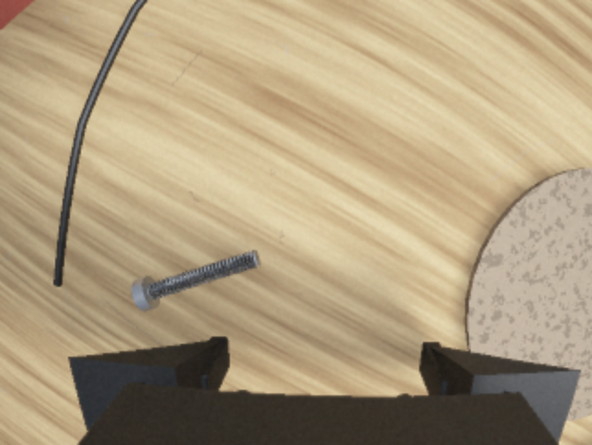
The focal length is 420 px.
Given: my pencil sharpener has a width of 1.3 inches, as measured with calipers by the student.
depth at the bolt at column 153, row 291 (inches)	5.2
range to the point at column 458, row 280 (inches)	5.1
